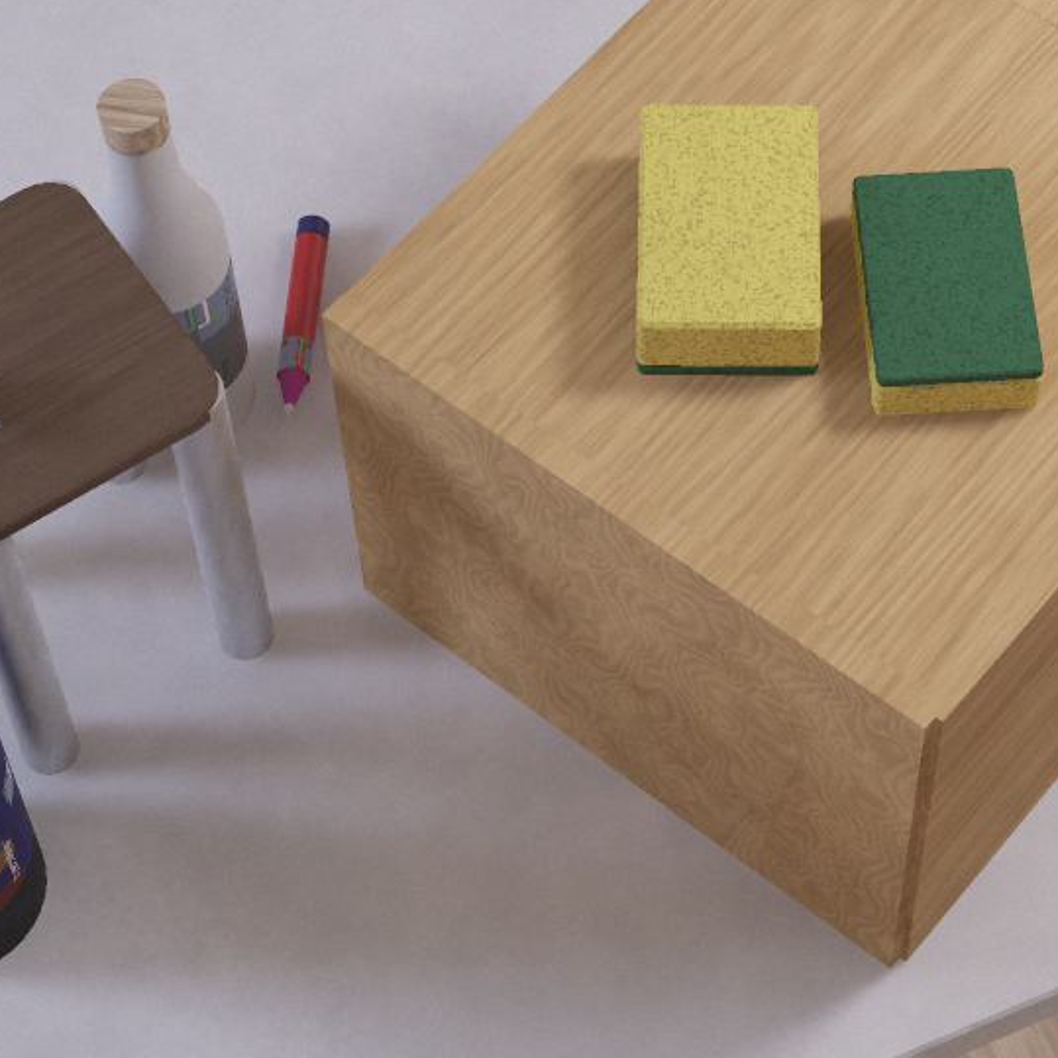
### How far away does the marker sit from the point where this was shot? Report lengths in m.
1.63 m

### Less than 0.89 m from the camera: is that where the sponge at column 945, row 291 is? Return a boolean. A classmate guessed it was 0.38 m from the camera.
False

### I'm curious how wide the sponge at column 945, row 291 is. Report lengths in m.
0.07 m

